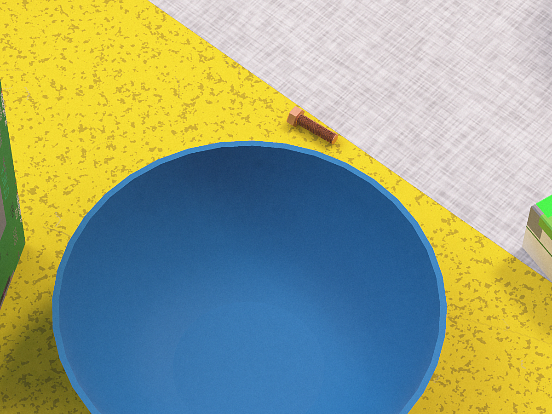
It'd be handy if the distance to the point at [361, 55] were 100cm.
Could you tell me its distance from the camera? About 108.9cm.
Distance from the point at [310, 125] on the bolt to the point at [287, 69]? About 4.2cm.
